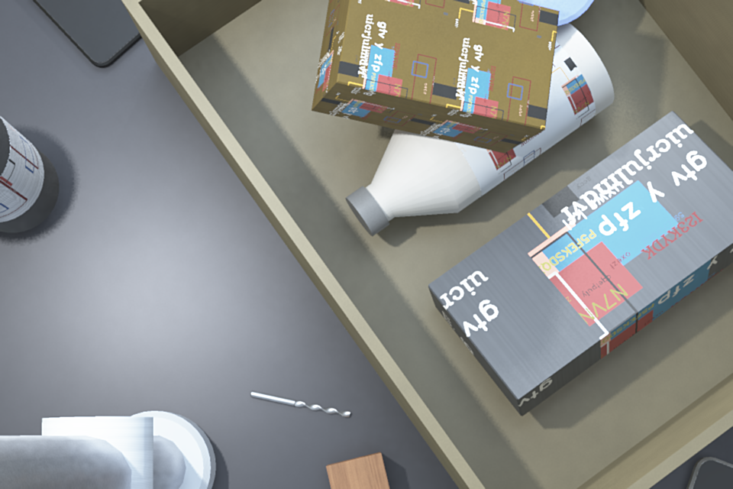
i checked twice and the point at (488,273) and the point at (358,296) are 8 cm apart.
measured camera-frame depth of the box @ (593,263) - 66 cm
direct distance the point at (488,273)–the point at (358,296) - 8 cm
